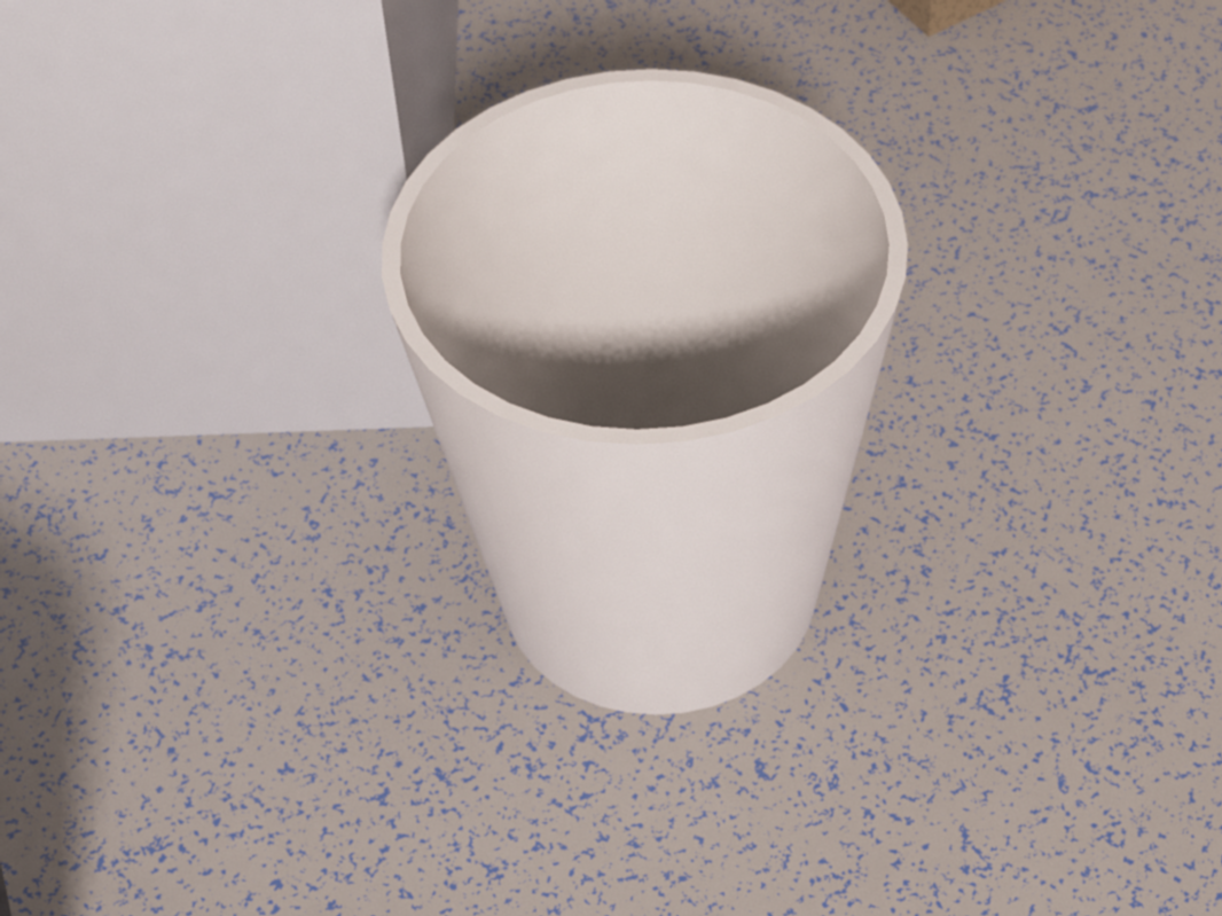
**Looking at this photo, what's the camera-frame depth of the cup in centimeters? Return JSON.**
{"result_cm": 47.9}

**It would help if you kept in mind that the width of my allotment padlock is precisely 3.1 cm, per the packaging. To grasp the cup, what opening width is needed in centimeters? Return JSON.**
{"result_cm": 8.1}

